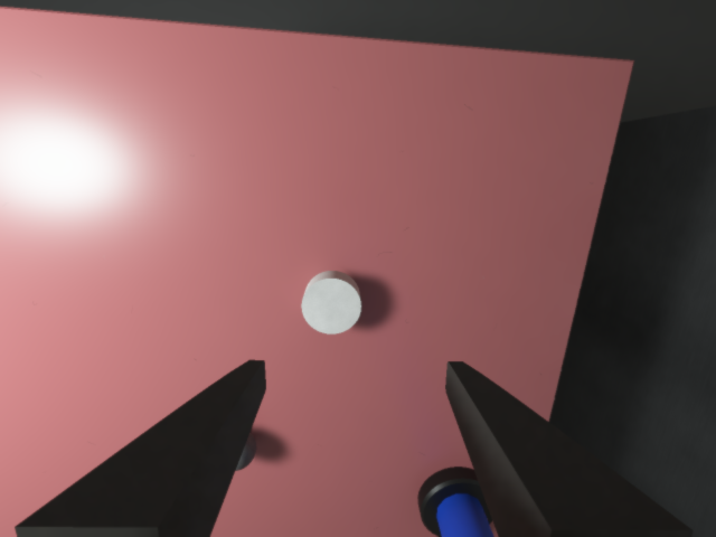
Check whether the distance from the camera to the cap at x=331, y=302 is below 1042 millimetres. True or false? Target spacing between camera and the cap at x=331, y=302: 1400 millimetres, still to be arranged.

true

